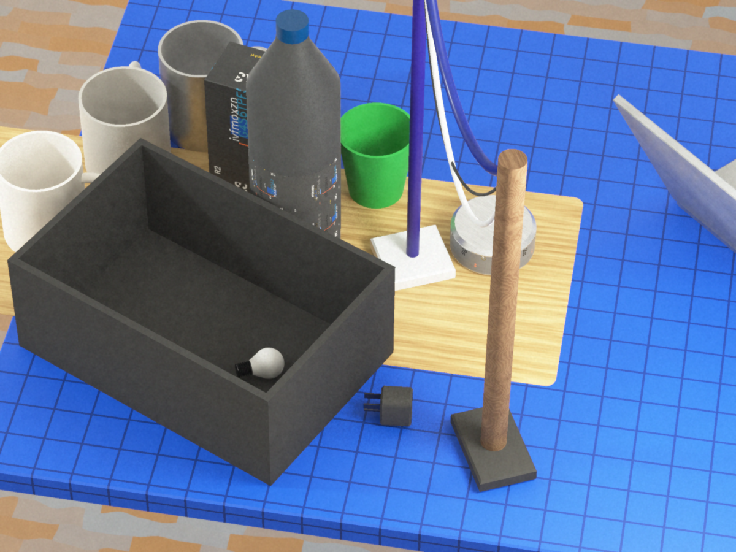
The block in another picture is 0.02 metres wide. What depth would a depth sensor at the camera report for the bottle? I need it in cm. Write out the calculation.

Real span ≈ 8.7 cm
Edge pixels: (247, 124), (340, 124)
Span in the image = 340 - 247 = 93 px
Focal length ≈ 2540 px
Distance = focal length * real span / span in the image = 2540 * 8.7 / 93 = 237.6 cm
